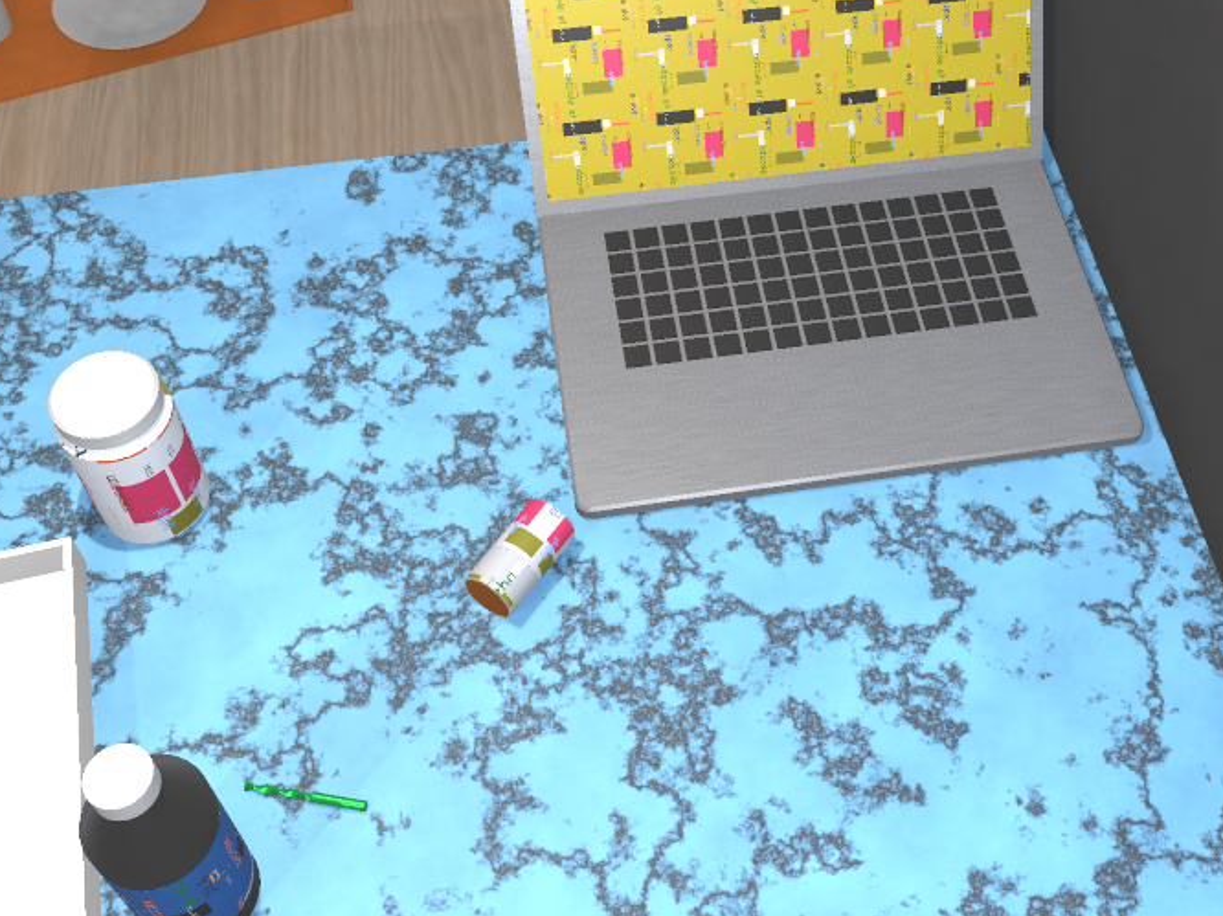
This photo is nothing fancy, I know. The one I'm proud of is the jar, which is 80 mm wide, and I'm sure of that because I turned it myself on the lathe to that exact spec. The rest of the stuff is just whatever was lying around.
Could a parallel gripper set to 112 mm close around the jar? yep
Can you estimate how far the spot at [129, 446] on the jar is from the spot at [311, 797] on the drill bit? 276 mm
